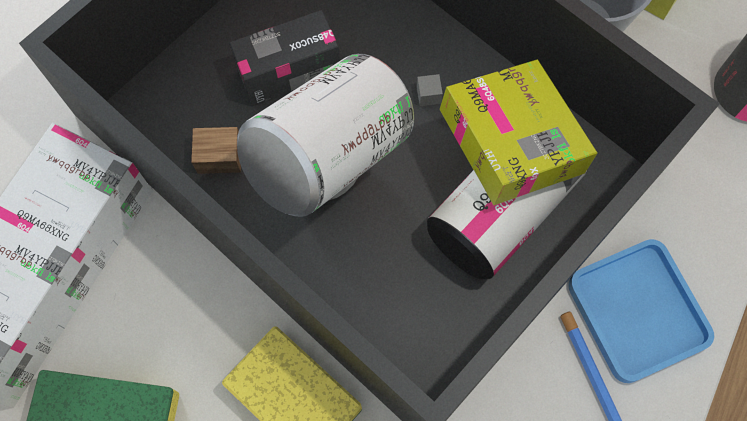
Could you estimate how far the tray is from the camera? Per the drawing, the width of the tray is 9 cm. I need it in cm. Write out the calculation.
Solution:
True size: about 9.0 cm, as given
Edge pixels: (592, 335), (687, 285)
Size in pixels = sqrt((687 - 592)^2 + (335 - 285)^2) = 107 px
Focal length: about 860 px
Distance from the camera = focal length * true size / size in pixels = 860 * 9.0 / 107 = 72.3 cm
